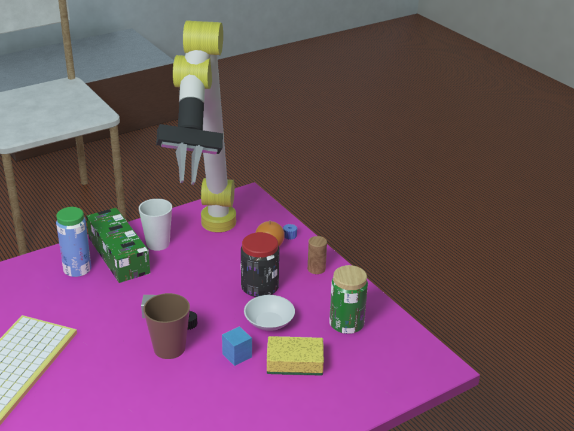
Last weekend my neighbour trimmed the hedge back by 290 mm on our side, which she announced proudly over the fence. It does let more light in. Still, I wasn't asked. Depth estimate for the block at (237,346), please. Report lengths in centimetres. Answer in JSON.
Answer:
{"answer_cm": 172}
